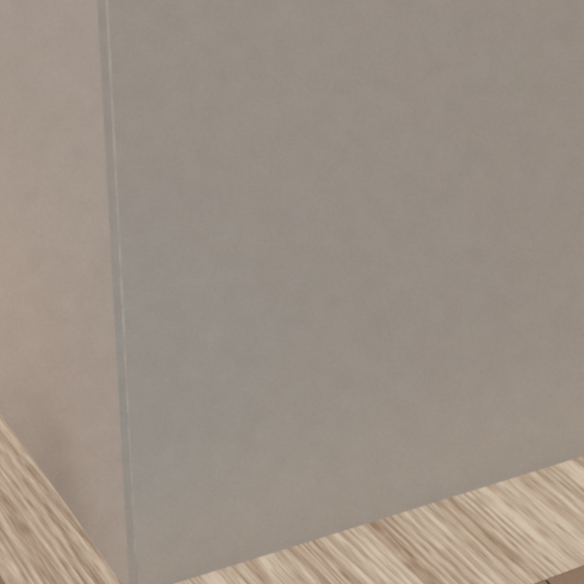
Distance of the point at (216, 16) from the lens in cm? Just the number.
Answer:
74.9
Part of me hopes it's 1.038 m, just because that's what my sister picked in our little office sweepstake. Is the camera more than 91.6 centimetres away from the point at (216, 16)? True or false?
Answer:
false
